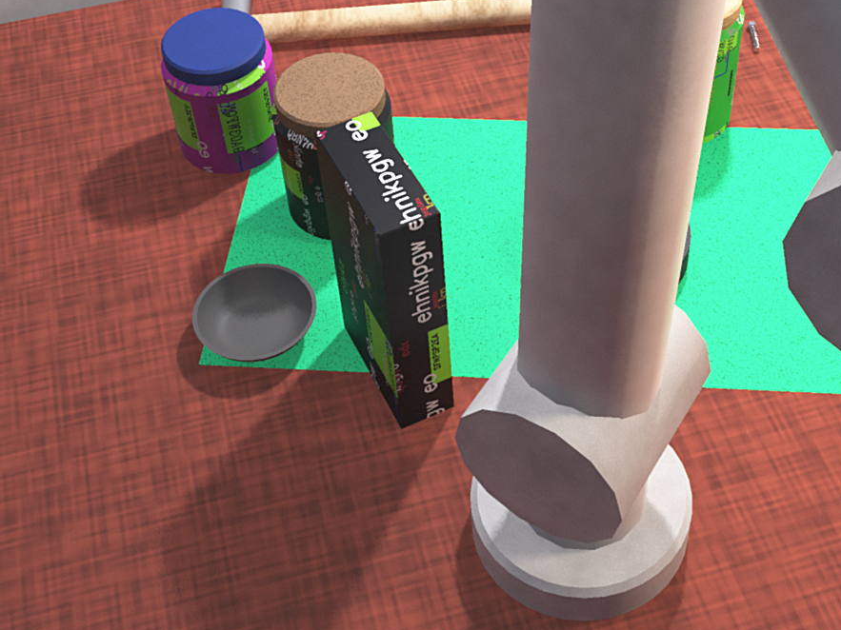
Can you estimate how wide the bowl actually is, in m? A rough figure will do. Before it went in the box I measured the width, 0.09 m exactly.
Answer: 0.09 m
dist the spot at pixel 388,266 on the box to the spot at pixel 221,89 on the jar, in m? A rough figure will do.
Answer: 0.3 m
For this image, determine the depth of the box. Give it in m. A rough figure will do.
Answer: 0.84 m
